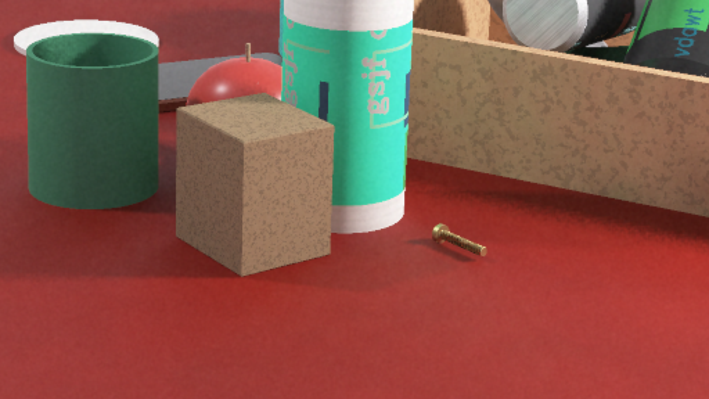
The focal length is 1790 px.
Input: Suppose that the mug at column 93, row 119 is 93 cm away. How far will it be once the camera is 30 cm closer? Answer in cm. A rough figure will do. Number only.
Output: 63
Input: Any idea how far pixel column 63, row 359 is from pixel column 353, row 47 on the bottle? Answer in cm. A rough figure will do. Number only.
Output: 22
